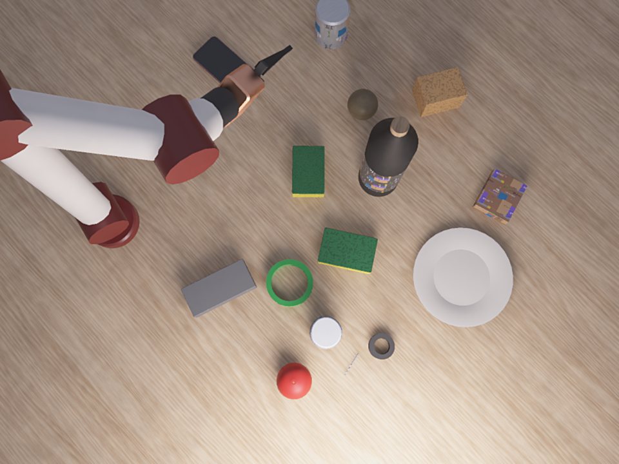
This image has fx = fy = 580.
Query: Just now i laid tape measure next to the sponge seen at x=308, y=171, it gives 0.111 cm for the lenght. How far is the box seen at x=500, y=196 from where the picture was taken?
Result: 1.229 m.
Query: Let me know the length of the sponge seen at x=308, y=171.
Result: 0.111 cm can't be right. It looks like about 0.111 m.
